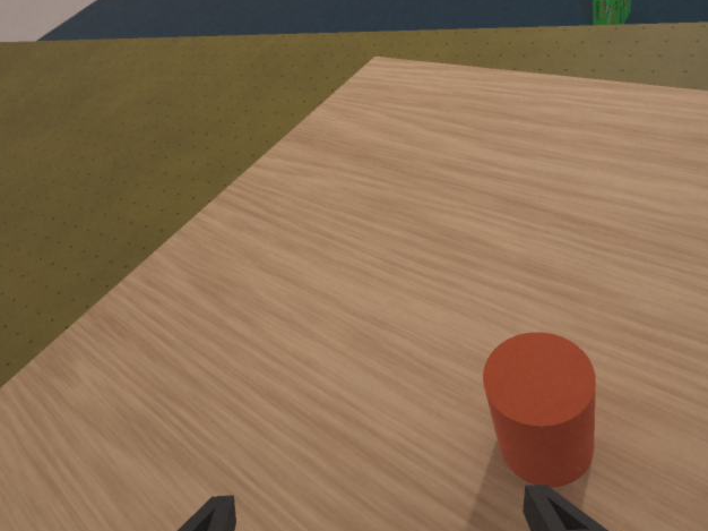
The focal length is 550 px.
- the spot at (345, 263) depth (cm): 26
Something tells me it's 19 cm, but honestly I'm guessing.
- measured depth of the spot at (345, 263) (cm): 26
